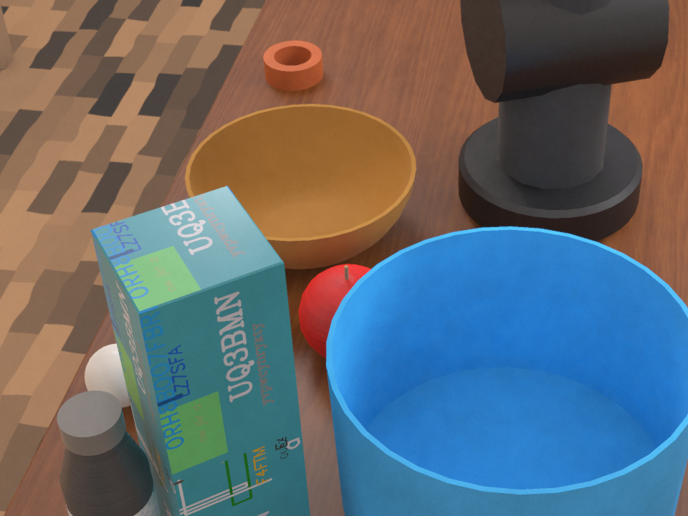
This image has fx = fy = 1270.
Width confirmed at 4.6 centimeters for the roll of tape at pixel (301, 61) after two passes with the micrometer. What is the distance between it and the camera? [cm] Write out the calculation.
True span ≈ 4.6 cm (from the question)
Edge pixels: (264, 65), (322, 65)
Span in the image = 322 - 264 = 58 px
Distance from the camera = focal length × true span / span in the image = 1270 × 4.6 / 58 = 100.7 cm
